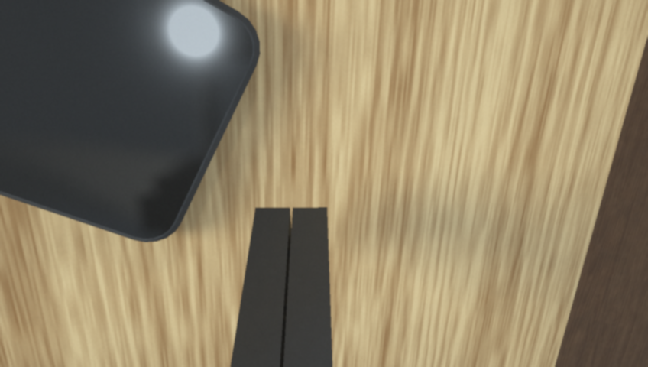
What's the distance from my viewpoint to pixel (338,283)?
6 inches.
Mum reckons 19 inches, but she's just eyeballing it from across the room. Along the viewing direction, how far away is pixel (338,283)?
6 inches.
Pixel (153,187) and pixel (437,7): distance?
4 inches.
